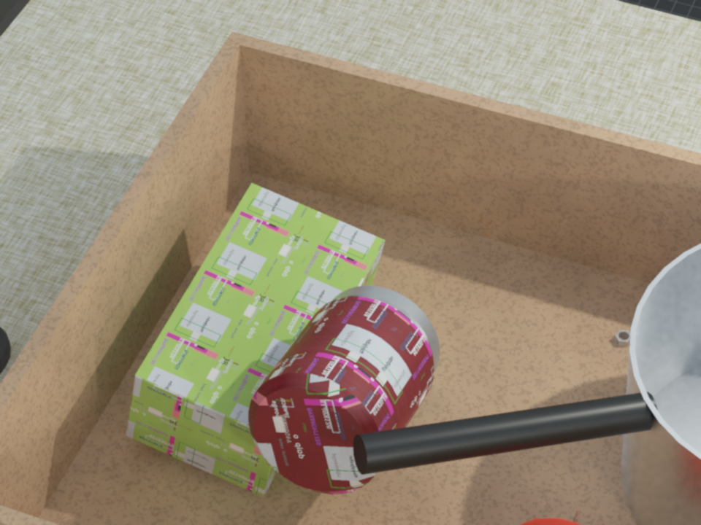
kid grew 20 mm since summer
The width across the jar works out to 77 mm.
